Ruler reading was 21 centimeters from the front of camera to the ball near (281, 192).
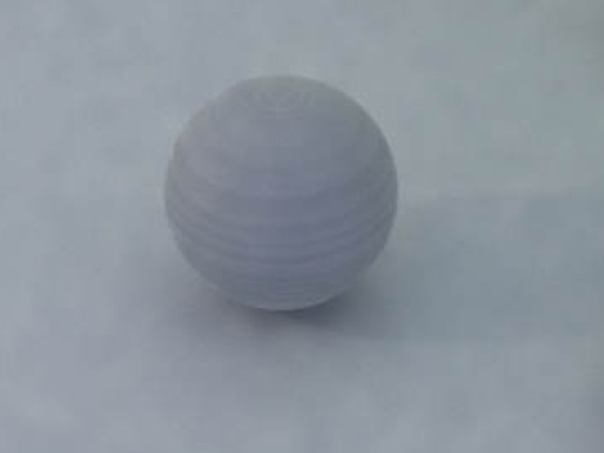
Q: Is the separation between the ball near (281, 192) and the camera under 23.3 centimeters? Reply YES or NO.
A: YES
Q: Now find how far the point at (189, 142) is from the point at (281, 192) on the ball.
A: About 1.4 centimeters
